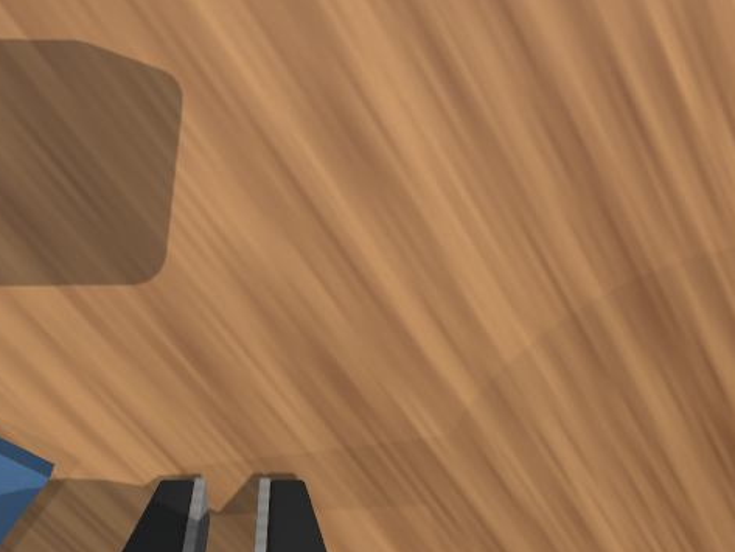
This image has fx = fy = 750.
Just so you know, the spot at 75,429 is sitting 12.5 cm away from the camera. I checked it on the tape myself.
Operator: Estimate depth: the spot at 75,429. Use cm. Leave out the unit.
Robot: 12.5
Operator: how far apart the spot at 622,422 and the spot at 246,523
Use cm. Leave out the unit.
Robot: 7.1
